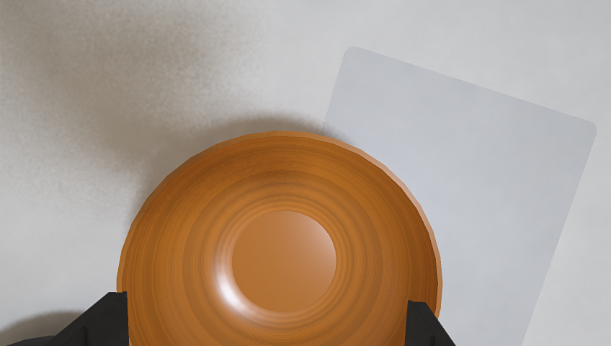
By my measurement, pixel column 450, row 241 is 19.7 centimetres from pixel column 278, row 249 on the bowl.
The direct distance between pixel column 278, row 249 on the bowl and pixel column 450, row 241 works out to 19.7 centimetres.
